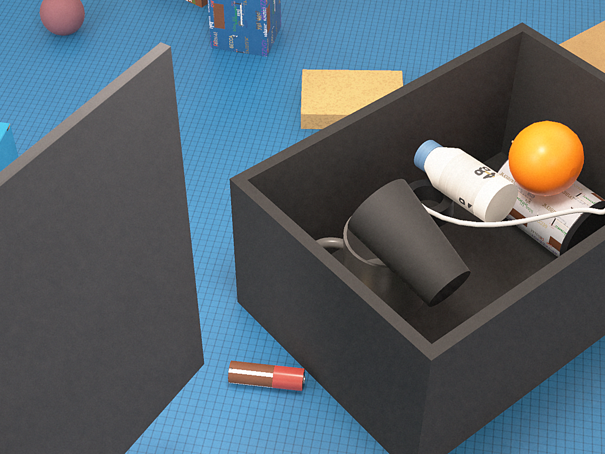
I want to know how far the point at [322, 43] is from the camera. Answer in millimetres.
Roughly 1388 millimetres from the viewpoint.
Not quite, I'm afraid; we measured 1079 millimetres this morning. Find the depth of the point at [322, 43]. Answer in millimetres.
I'll go with the given 1079 millimetres.
